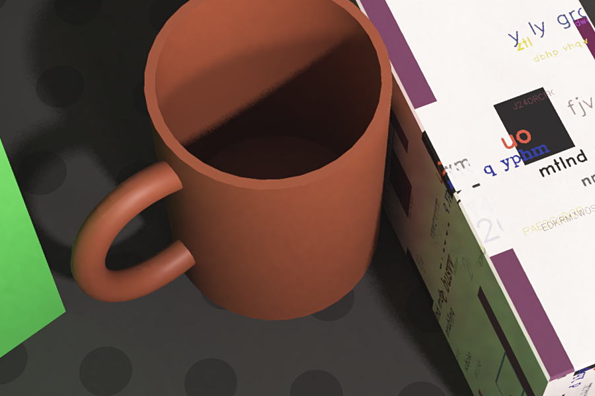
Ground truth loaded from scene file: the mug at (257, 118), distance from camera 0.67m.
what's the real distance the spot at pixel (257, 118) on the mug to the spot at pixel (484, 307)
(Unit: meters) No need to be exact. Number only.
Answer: 0.15
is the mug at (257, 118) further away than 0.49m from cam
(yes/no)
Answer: yes
